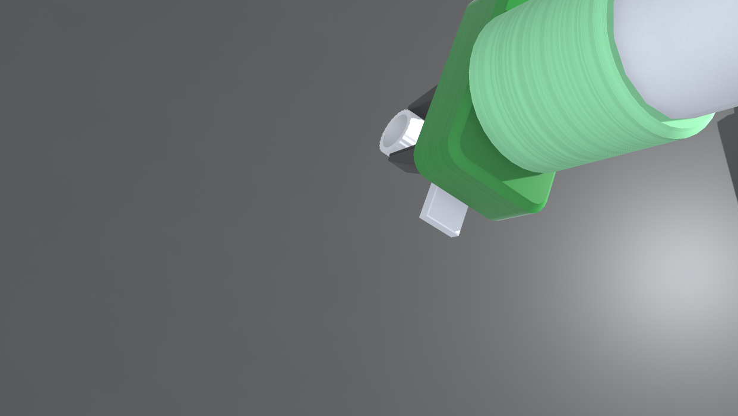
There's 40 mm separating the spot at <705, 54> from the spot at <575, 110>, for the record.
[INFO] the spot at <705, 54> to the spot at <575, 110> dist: 40 mm
